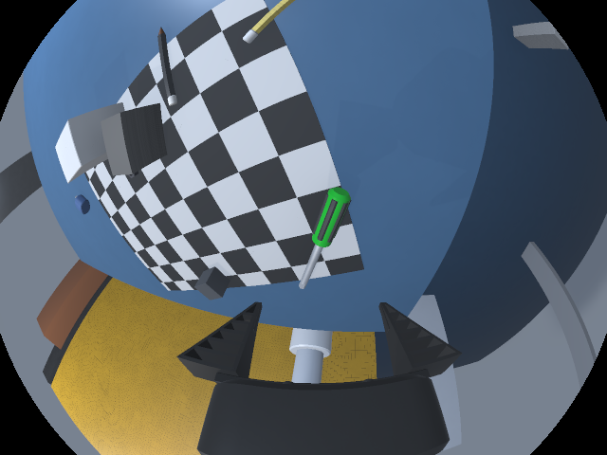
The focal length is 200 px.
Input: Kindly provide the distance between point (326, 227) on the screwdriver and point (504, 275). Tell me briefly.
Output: approx 202.2 centimetres
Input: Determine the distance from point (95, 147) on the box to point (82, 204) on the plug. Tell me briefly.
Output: They're about 25.4 centimetres apart.
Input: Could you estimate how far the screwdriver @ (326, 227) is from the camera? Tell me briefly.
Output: I'd estimate 17.1 centimetres.
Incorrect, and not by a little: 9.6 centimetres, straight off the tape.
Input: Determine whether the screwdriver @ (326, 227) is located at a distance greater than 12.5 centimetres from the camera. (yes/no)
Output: No
